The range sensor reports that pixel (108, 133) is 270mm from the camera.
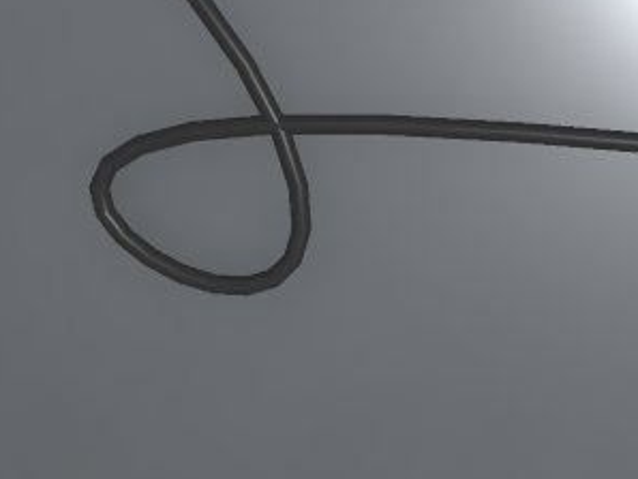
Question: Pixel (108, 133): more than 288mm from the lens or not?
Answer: no

